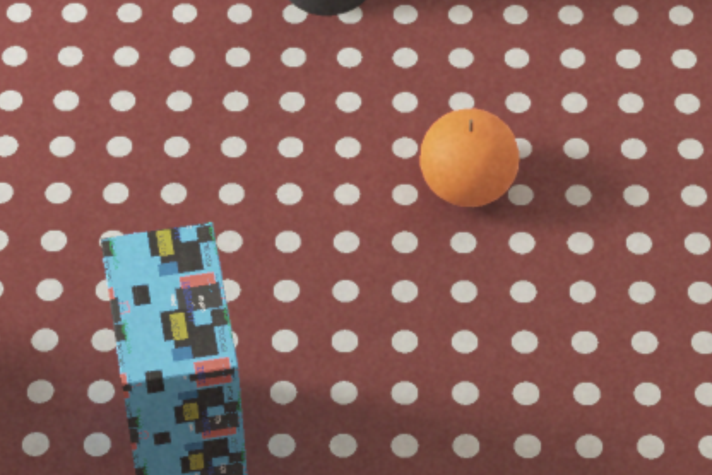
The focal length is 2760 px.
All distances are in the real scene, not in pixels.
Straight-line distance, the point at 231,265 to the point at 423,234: 0.12 metres.
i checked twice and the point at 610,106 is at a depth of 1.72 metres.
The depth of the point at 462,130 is 1.64 metres.
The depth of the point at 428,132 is 1.66 metres.
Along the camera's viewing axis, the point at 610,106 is 1.72 metres out.
